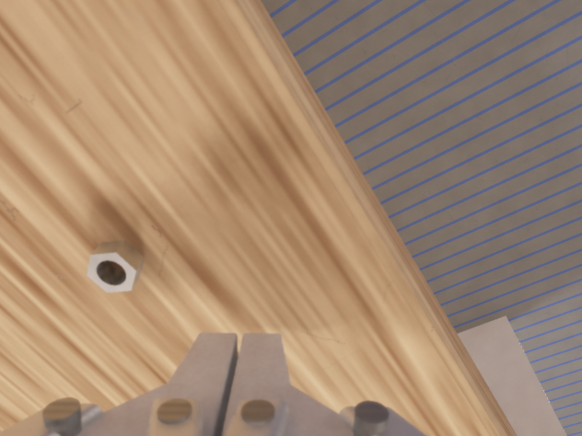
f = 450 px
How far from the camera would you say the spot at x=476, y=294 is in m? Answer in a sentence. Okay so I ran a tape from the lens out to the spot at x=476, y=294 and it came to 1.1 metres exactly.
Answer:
The range from the camera to the spot at x=476, y=294 is 1.1 metres.
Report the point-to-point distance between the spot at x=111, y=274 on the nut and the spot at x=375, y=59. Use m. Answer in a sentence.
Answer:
As the crow flies, the spot at x=111, y=274 on the nut to the spot at x=375, y=59 is 0.831 metres.
